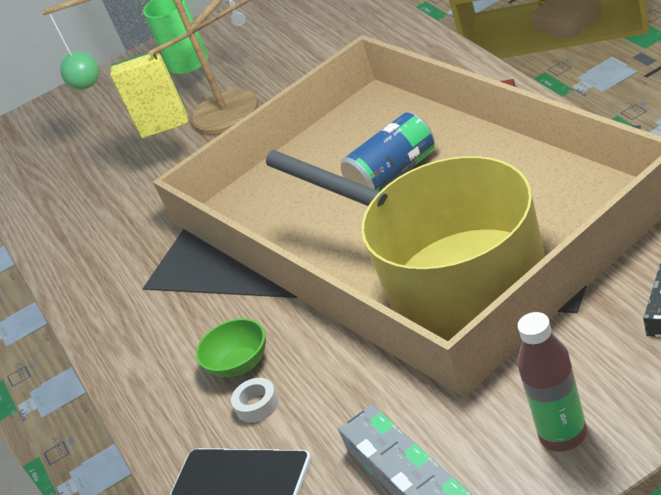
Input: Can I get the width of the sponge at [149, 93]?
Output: I'd estimate 0.08 m.
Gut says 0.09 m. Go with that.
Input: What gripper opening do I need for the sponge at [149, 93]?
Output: About 0.08 m.
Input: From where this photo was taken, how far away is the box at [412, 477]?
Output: Close to 1.21 m.
